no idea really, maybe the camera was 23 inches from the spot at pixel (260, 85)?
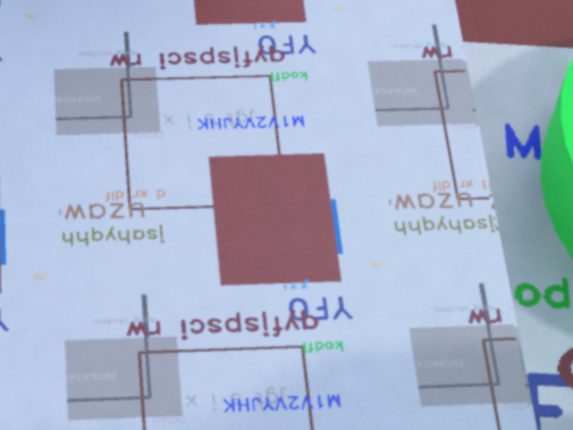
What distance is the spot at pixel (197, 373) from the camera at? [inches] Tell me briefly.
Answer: Roughly 15.2 inches.
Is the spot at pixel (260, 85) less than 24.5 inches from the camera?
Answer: Yes
